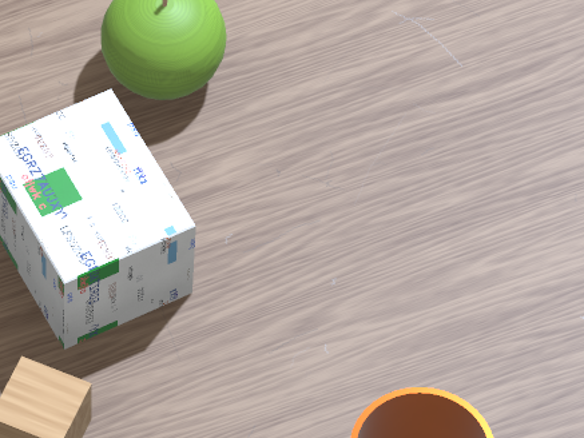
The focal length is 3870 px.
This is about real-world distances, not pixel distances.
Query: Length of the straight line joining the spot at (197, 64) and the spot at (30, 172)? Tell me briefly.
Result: ~0.1 metres
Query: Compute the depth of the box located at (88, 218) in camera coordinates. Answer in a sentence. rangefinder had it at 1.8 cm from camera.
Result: It looks closer to 1.8 metres, so I'd double-check that 1.8 cm.
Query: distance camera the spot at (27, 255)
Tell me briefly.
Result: The spot at (27, 255) sits about 1.8 metres away.
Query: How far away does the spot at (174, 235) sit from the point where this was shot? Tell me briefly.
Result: 1.8 metres from the camera.
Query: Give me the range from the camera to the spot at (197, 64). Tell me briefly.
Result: Depth: 1.9 metres.
